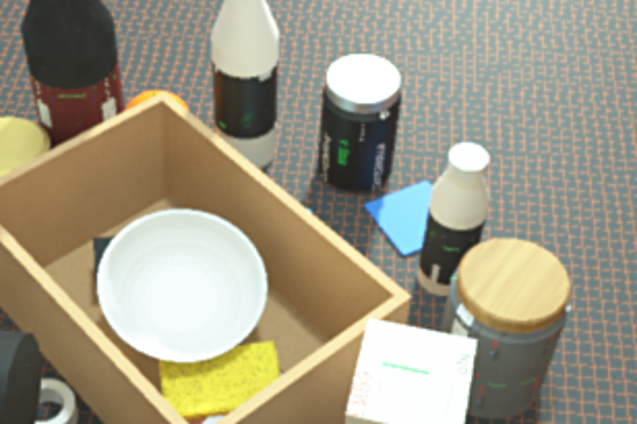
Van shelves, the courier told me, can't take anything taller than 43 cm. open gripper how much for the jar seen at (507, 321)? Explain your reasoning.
Distance ≈ 79.4 cm
Edges: (446, 310), (556, 347)
Apparent size = sqrt((556 - 446)^2 + (347 - 310)^2) = 116 px
Focal length ≈ 1070 px
Physical size = distance * apparent size / focal length = 79.4 * 116 / 1070 = 8.6 cm
